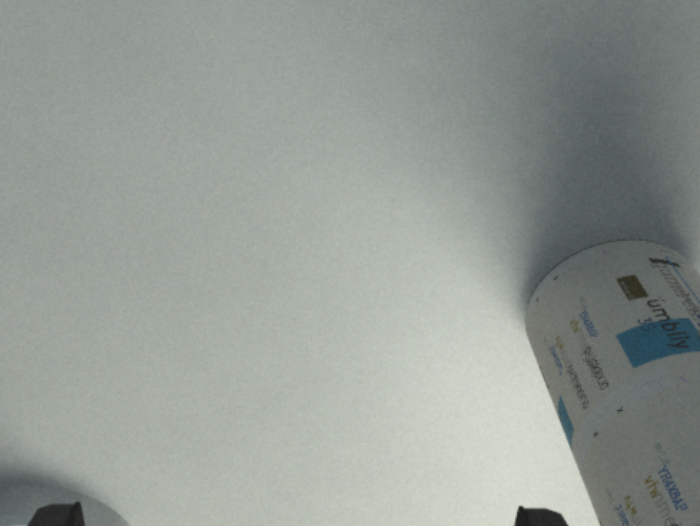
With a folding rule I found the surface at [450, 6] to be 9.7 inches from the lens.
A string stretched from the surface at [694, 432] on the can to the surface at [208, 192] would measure 7.2 inches.
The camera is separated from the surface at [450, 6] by 9.7 inches.
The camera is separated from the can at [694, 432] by 8.6 inches.
